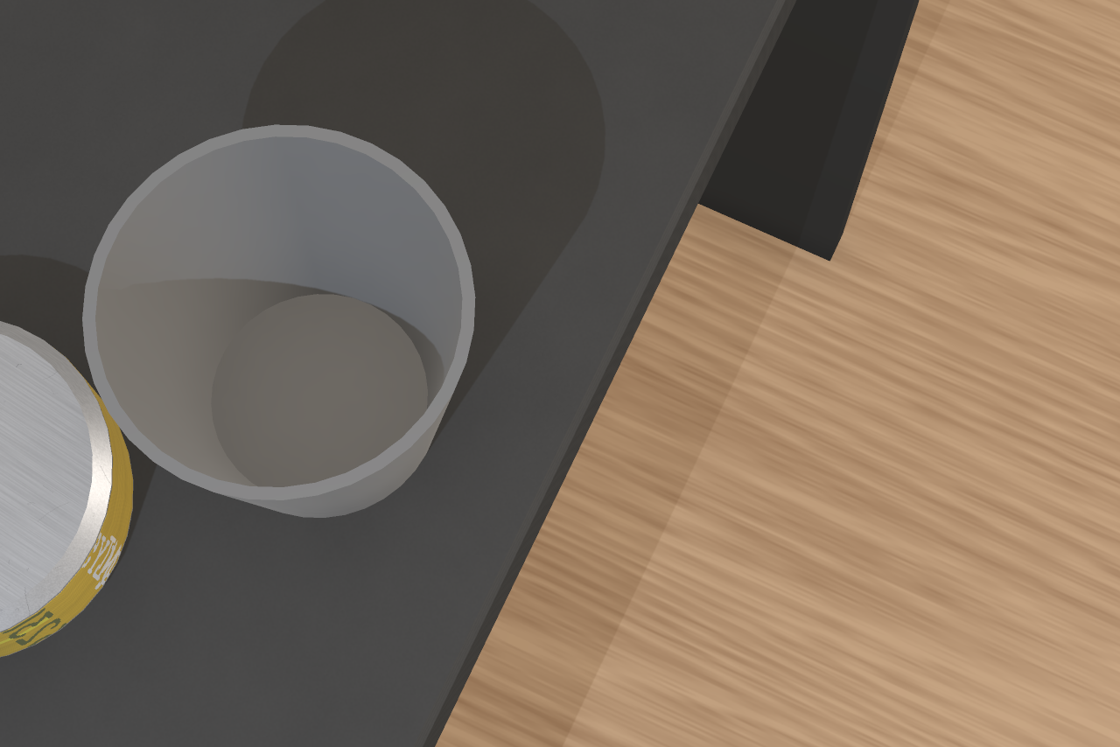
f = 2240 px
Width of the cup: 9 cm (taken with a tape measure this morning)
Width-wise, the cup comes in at 9 cm.
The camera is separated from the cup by 59.8 cm.
